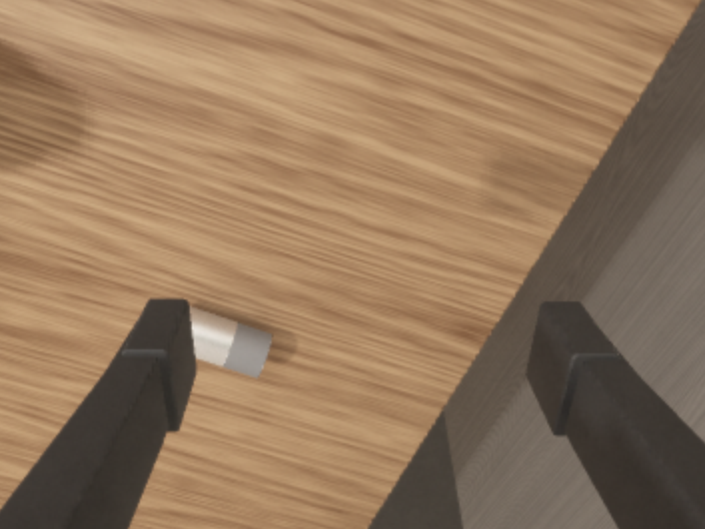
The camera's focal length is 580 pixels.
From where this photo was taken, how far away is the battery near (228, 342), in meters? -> 0.311 m
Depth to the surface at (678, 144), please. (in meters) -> 0.522 m
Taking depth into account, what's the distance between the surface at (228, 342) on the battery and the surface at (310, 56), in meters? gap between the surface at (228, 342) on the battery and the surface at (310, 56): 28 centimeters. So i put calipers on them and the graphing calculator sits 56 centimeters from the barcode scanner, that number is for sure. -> 0.28 m
